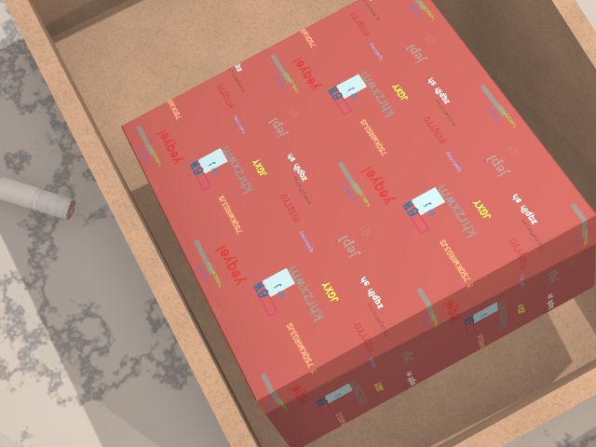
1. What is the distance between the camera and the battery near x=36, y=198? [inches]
27.5
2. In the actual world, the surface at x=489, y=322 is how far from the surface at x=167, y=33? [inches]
12
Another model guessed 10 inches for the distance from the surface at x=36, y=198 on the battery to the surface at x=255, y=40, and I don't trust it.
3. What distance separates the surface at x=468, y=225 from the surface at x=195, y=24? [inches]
10.9
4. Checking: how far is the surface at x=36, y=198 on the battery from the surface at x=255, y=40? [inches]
7.1
